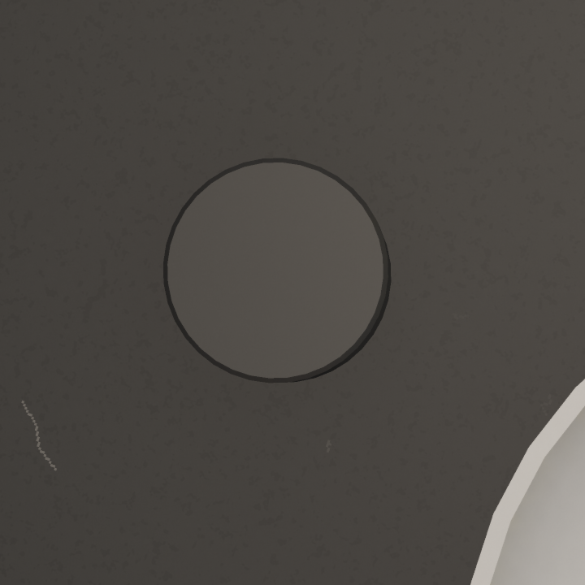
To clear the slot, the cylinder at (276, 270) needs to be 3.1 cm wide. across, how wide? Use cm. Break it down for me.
Depth ~ 48.0 cm
Endpoints: (163, 270), (390, 270)
Span in pixels = 390 - 163 = 227 px
Focal length ~ 2870 px
True span = depth * span in pixels / focal length = 48.0 * 227 / 2870 = 3.8 cm
